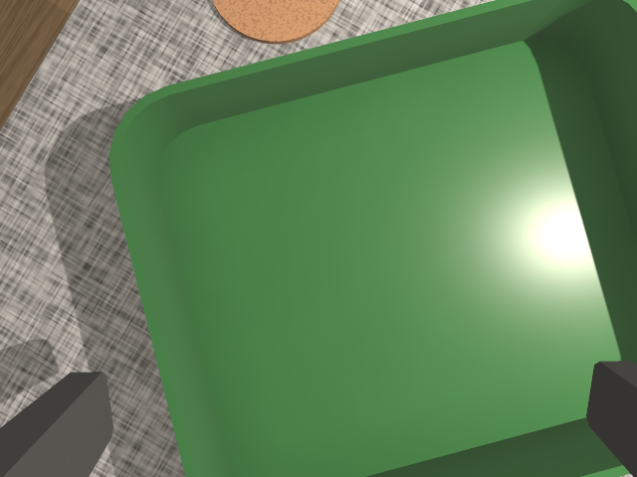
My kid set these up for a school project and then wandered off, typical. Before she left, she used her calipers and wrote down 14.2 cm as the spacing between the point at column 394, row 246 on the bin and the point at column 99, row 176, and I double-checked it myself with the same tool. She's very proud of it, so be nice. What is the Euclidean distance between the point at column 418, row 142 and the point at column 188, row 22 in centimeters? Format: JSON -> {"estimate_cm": 12.3}
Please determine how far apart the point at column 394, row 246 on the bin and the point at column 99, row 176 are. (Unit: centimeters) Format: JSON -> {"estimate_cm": 14.2}
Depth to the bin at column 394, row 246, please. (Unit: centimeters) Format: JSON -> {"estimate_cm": 20.5}
